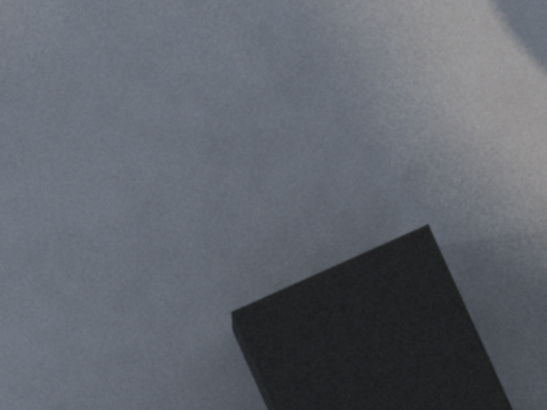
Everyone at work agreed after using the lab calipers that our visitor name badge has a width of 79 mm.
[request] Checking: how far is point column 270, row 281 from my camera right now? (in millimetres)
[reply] 665 mm
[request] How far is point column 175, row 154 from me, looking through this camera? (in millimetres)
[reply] 668 mm
